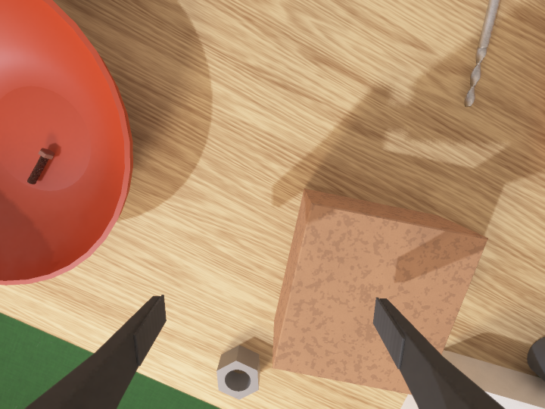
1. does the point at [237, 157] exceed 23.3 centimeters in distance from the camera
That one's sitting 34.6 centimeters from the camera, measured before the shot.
yes
